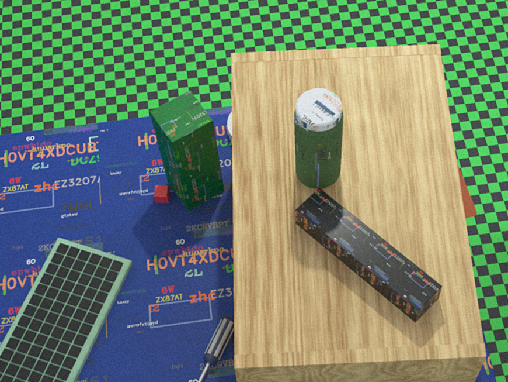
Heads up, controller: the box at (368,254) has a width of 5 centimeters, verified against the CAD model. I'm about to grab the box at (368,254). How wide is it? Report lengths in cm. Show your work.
Real span ≈ 5.0 cm (your figure)
There's nothing to calculate: the width is 5.0 cm.
